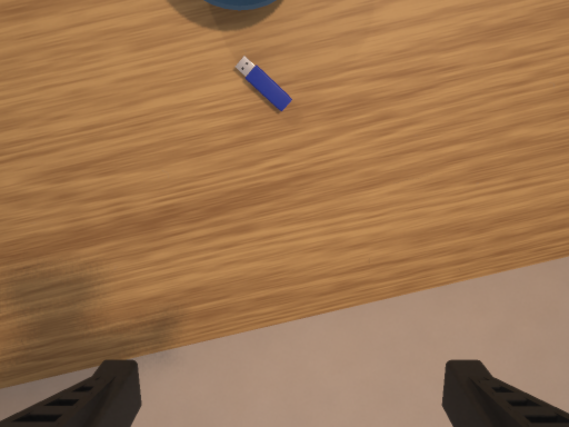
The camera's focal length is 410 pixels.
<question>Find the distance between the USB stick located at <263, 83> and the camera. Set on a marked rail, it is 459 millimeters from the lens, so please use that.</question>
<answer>459 millimeters</answer>
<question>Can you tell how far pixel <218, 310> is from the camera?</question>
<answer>about 562 millimeters</answer>
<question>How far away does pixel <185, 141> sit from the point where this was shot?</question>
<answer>about 483 millimeters</answer>
